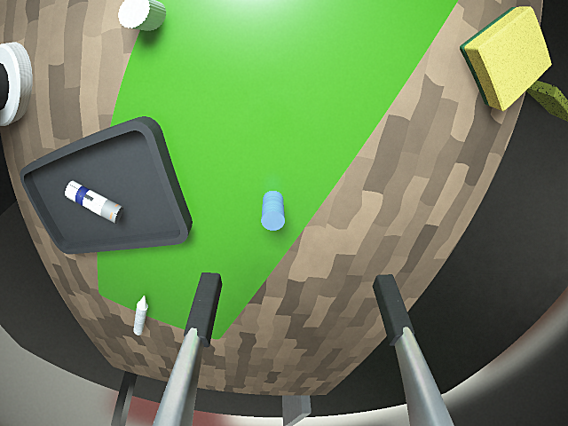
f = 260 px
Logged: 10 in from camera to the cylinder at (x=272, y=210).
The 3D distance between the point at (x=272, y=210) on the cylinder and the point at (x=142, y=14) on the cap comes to 8.9 in.
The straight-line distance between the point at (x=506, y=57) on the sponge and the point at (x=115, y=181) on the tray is 18.8 in.
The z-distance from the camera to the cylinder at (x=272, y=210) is 10 in.
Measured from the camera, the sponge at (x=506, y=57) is 6.4 in away.
